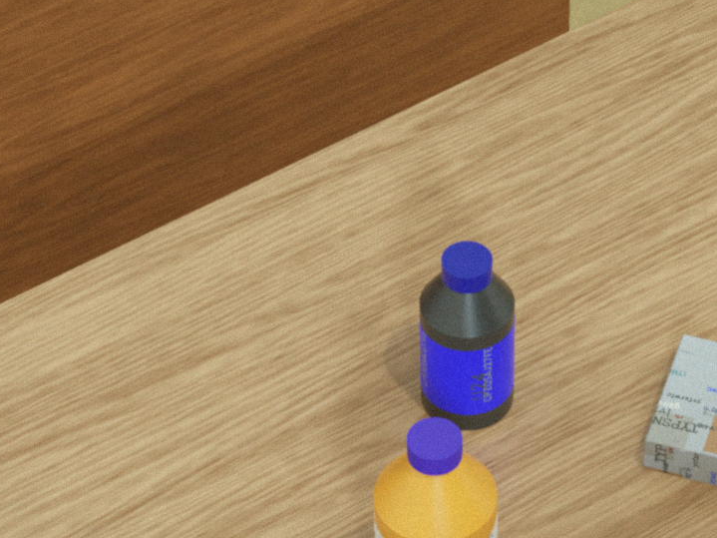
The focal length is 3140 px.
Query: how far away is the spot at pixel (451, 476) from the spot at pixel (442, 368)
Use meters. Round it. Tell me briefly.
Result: approx 0.2 m
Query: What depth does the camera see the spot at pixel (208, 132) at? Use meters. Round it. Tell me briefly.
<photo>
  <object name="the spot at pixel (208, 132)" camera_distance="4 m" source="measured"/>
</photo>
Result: Using the given value, 4 m.
